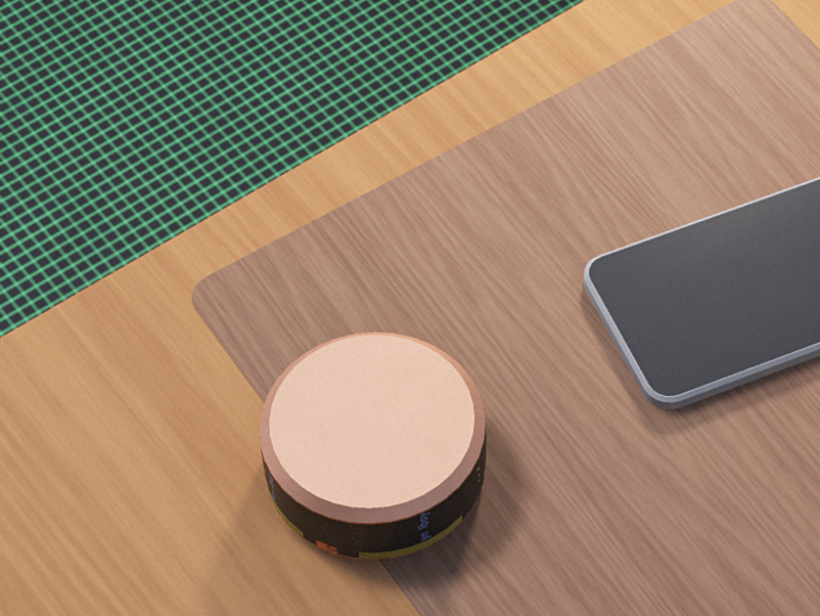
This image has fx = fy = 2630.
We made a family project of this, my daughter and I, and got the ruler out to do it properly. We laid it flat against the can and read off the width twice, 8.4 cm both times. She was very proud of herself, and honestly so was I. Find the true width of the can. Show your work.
Real span = 8.4 cm (as stated)
Answer: 8.4 cm
